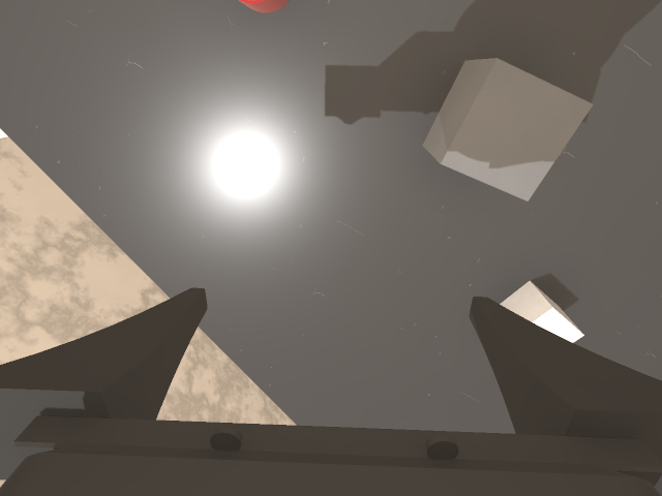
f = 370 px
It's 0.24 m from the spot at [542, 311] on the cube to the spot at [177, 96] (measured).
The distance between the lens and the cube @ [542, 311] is 0.22 m.
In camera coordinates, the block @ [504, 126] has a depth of 0.16 m.
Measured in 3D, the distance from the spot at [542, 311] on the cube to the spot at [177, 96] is 0.24 m.
